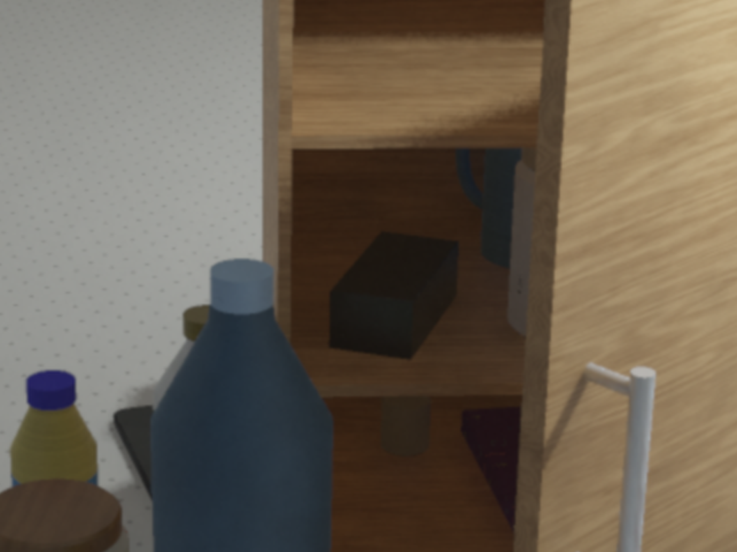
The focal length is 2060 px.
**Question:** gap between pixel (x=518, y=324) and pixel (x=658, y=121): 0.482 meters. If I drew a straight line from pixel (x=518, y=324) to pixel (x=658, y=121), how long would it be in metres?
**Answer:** 0.482 meters.

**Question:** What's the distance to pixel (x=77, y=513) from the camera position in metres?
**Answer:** Roughly 1.535 meters.

